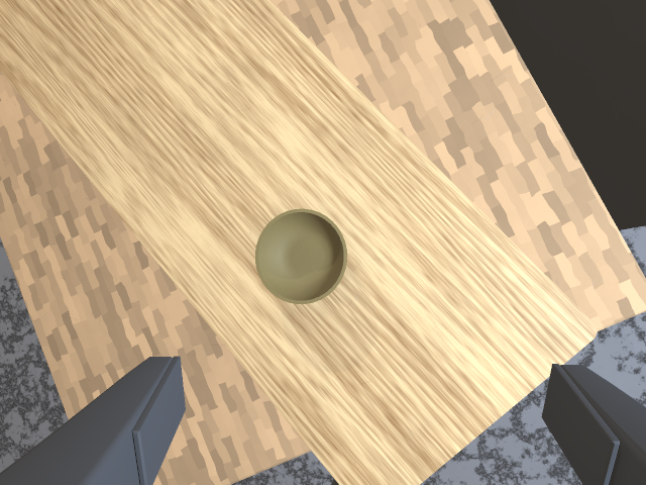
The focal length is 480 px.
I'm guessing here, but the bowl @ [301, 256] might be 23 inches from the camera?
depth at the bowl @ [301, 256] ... 17 inches
